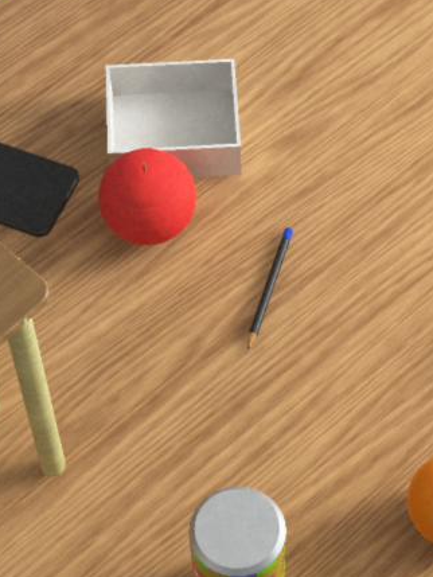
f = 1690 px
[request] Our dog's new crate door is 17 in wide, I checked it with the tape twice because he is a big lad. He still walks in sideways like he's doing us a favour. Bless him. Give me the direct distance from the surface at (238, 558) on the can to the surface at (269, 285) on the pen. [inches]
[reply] 12.1 in
